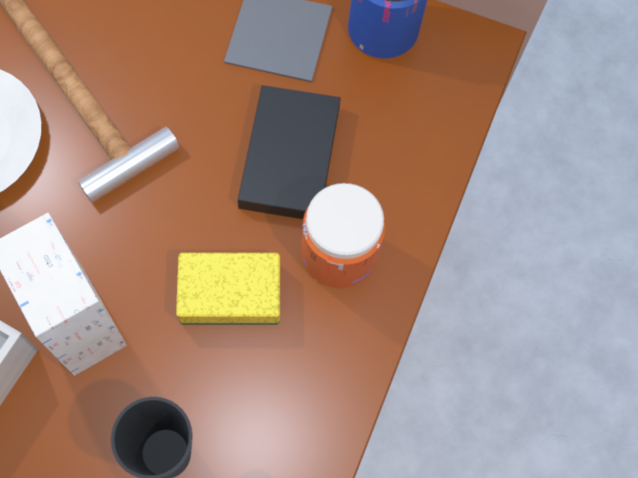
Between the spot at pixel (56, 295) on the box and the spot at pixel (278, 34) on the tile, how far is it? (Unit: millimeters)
429
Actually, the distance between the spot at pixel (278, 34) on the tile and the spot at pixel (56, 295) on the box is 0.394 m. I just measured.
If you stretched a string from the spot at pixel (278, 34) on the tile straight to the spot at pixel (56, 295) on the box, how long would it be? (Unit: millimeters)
394
